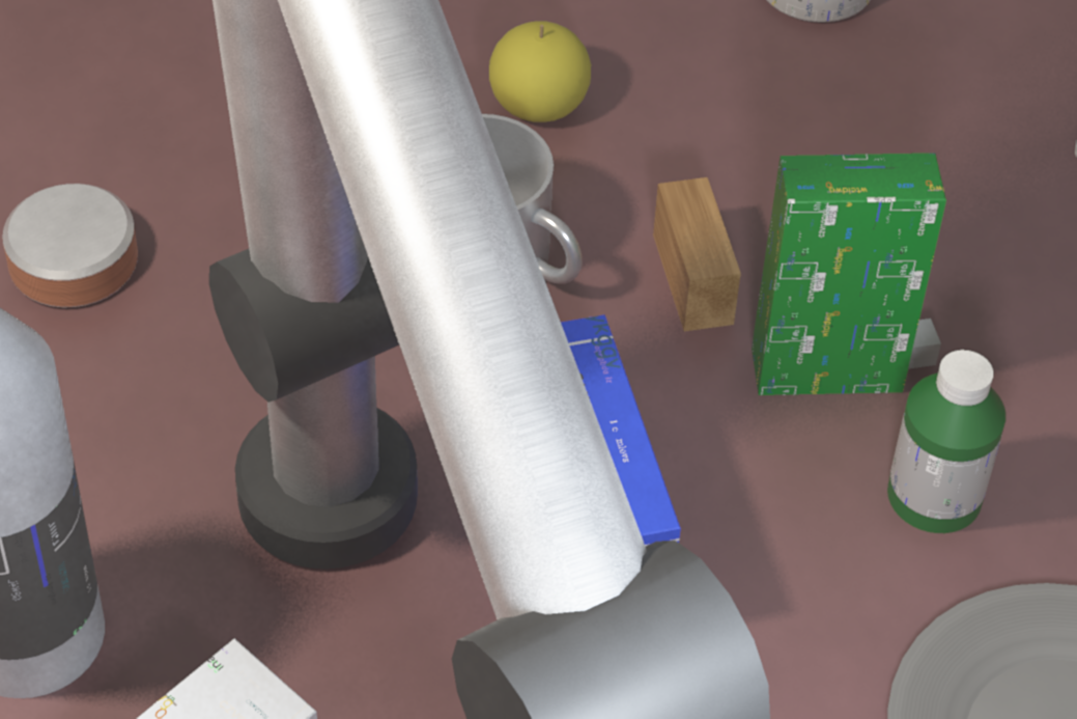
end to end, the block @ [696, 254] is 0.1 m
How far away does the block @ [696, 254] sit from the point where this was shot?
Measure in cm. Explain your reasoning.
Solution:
Physical span ≈ 10.0 cm, as given
Endpoints: (673, 181), (719, 325)
Span in the image = √((719 - 673)² + (325 - 181)²) = 151 px
Focal length ≈ 2370 px
Distance = focal length · physical span / span in the image = 2370 · 10.0 / 151 = 157.0 cm
